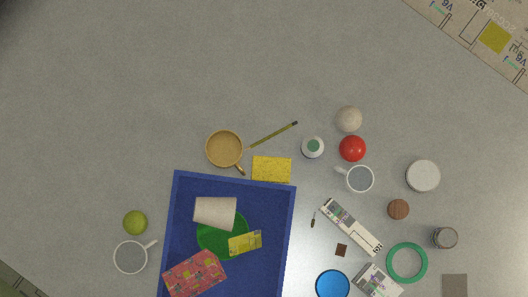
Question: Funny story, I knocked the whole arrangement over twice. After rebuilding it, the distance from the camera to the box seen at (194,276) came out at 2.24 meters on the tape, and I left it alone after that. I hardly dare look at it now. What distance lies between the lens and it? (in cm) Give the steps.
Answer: Depth = 224.0 cm (your figure)
So the depth is 224.0 cm.
